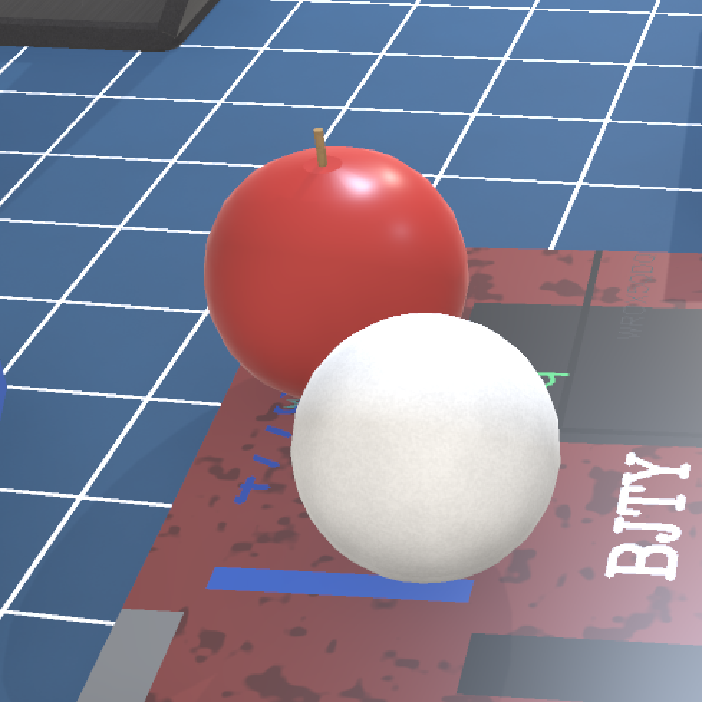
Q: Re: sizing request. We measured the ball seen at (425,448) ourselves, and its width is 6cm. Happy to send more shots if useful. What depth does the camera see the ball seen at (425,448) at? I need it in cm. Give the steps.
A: Physical size = 6.0 cm, as given
Opposite edges: (292, 447), (559, 447)
Apparent size = 559 − 292 = 267 px
Focal length ≈ 1940 px
Depth = focal length × physical size ÷ apparent size = 1940 × 6.0 ÷ 267 = 43.6 cm
